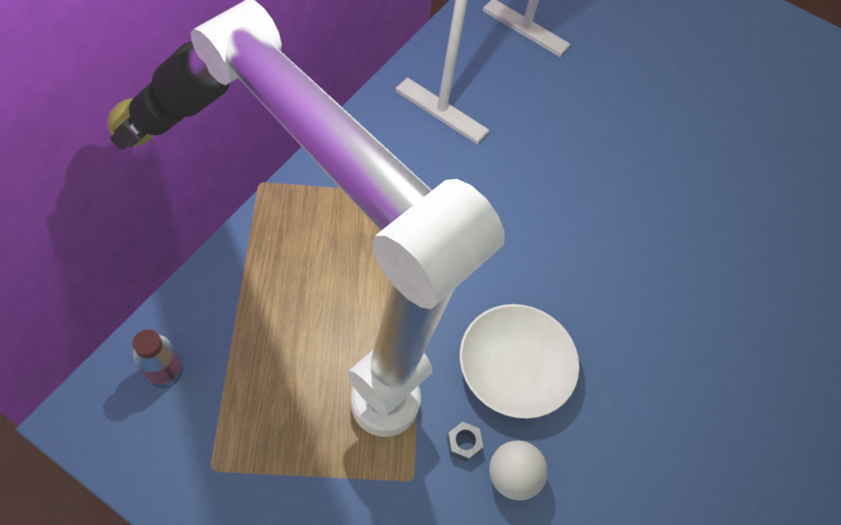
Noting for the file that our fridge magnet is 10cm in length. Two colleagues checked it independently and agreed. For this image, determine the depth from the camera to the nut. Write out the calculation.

Physical size ≈ 4.3 cm
Opposite edges: (447, 434), (481, 448)
Size in pixels = √((481 − 447)² + (448 − 434)²) = 37 px
Focal length ≈ 720 px
Depth = focal length × physical size ÷ size in pixels = 720 × 4.3 ÷ 37 = 83.7 cm
